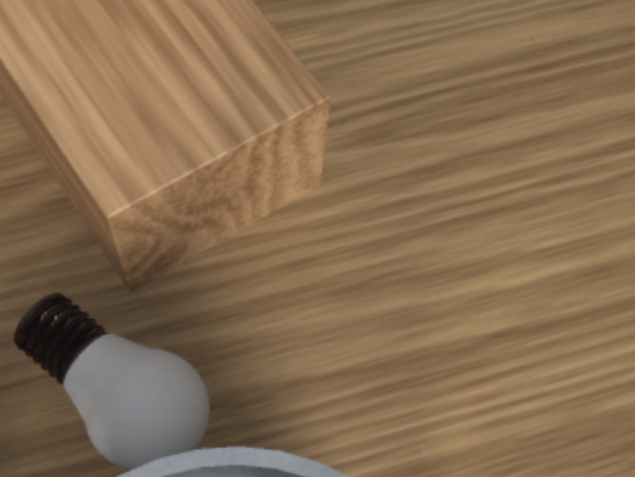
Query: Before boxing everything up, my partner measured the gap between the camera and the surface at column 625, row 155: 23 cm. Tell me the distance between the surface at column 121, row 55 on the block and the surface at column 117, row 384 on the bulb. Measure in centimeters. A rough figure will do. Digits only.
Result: 7
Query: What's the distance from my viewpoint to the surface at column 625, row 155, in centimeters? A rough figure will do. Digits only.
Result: 23
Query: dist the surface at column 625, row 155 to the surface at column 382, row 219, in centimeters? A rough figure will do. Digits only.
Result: 6
